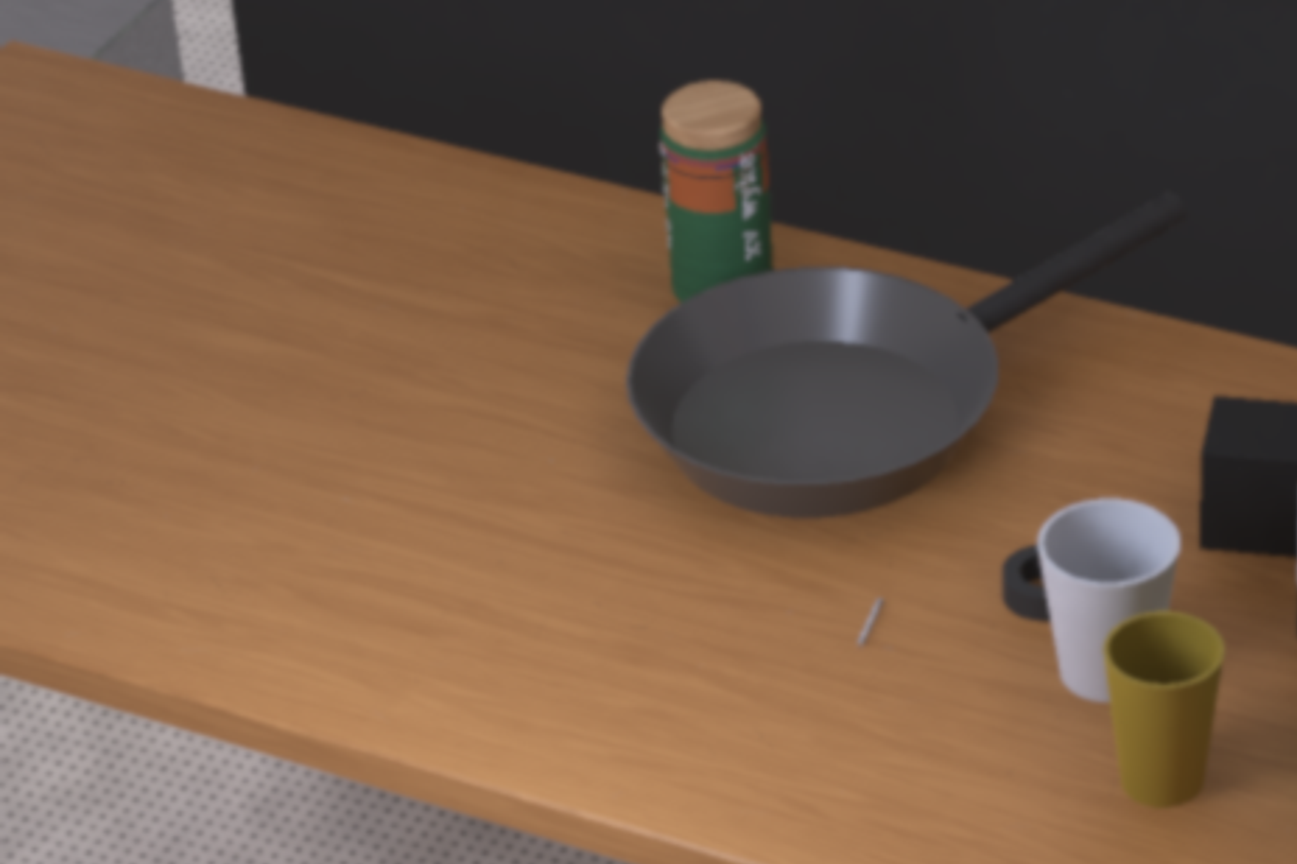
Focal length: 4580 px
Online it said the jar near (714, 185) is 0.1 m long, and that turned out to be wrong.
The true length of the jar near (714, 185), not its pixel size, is 0.13 m.
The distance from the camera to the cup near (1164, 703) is 2.61 m.
